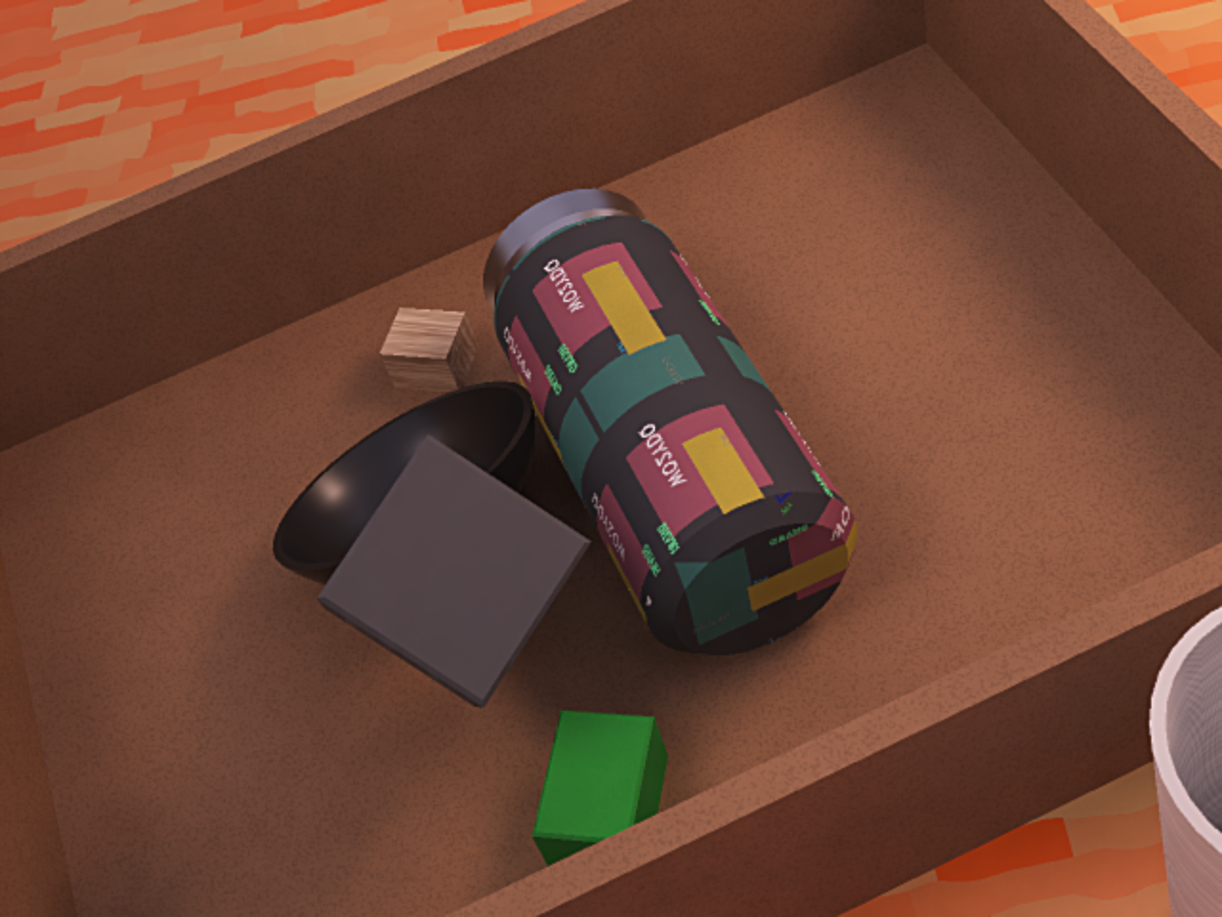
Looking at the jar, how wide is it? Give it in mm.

Approx. 62 millimeters

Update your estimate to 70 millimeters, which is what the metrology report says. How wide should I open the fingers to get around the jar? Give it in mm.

70 millimeters

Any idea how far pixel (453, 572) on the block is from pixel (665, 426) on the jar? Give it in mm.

Approx. 88 millimeters

